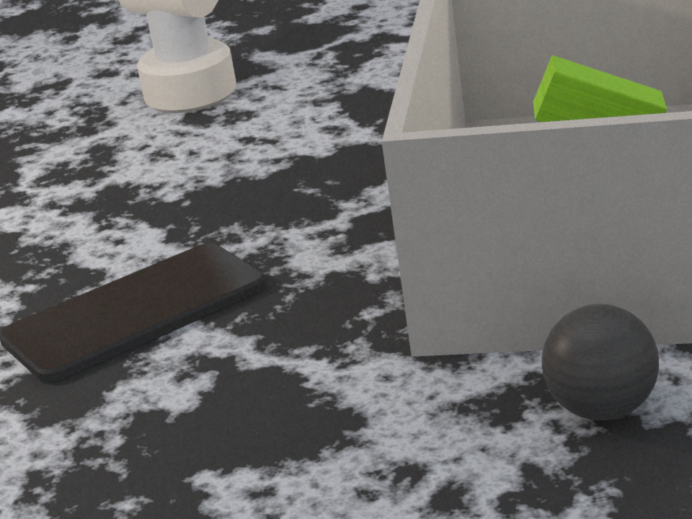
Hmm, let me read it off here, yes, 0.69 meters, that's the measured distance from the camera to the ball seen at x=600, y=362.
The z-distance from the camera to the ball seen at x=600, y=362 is 0.69 meters.
